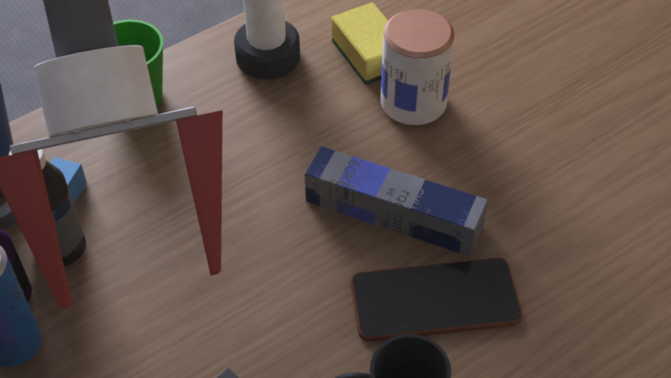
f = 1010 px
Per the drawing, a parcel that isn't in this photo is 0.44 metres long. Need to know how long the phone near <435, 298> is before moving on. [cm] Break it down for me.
Distance from the camera ≈ 96.8 cm
Endpoints: (354, 307), (515, 290)
Apparent span = √((515 − 354)² + (307 − 290)²) = 162 px
Real span = distance from the camera × apparent span ÷ focal length = 96.8 × 162 ÷ 1010 = 15.5 cm
